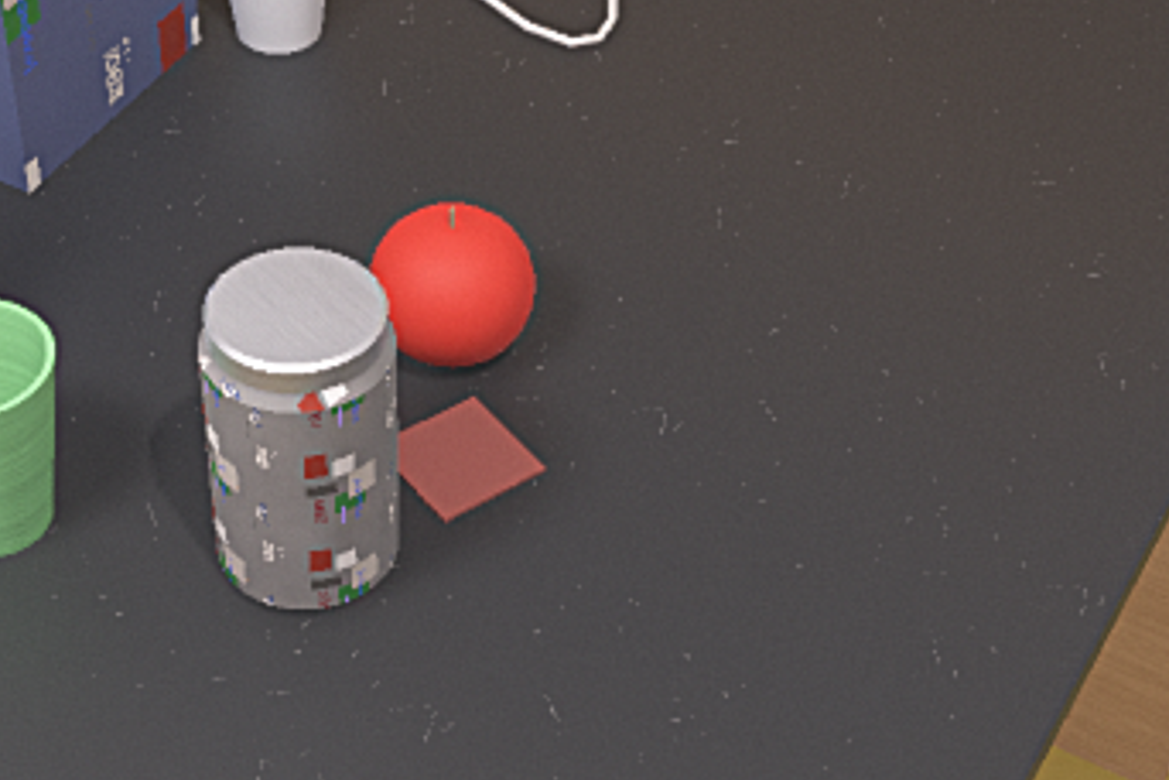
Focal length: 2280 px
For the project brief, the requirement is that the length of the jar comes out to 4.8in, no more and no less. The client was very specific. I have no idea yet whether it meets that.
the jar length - 5.9in
